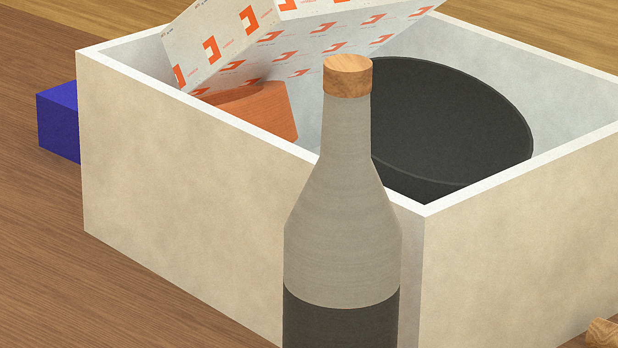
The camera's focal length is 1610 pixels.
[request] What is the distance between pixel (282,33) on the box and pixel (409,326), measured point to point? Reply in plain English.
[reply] My estimate is 27.6 cm.
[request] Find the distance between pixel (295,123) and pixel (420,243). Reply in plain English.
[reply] It comes to 46.7 cm.
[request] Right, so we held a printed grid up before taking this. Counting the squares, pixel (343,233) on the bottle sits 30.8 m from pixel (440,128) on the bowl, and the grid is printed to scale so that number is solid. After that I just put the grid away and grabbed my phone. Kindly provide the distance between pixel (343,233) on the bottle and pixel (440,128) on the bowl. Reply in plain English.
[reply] That 30.8 m doesn't fit this picture. I'd estimate 30.8 cm.
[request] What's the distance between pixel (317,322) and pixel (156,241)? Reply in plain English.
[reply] Straight line: 34.4 cm.
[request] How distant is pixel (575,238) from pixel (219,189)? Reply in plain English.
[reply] It comes to 27.5 cm.
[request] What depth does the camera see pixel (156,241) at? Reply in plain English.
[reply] About 133.3 cm.
